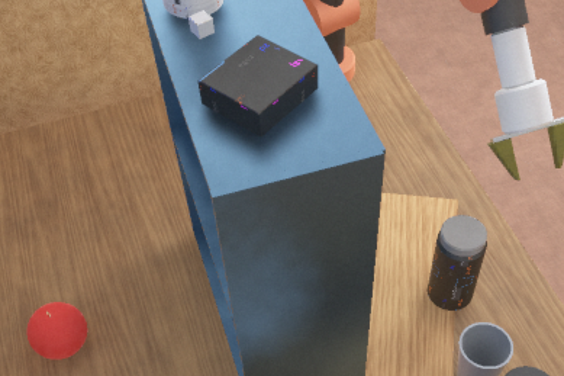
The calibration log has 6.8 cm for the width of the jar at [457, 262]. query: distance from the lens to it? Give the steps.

True size = 6.8 cm (from the question)
Edges: (433, 257), (478, 268)
Size in the image = sqrt((478 - 433)^2 + (268 - 257)^2) = 46 px
Focal length: about 750 px
Depth = focal length * true size / size in the image = 750 * 6.8 / 46 = 110.9 cm
